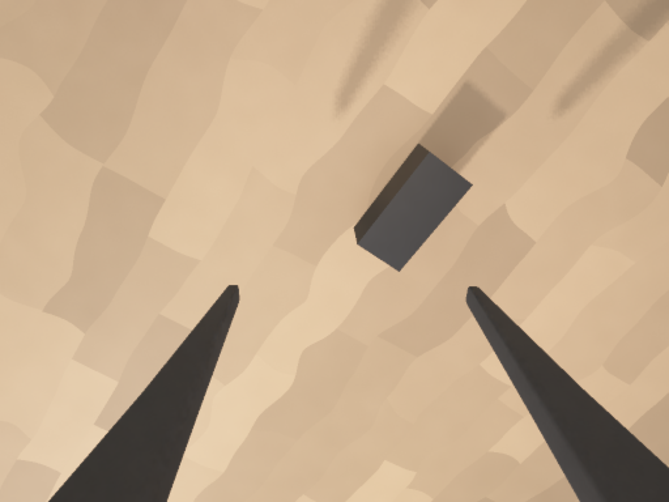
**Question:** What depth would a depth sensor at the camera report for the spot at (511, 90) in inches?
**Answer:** 6.4

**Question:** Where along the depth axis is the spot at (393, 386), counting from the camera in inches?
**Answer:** 8.6

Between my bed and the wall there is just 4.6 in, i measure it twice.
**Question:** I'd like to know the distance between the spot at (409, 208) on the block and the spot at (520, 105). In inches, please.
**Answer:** 2.4

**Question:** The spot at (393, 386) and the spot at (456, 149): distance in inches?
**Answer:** 4.9

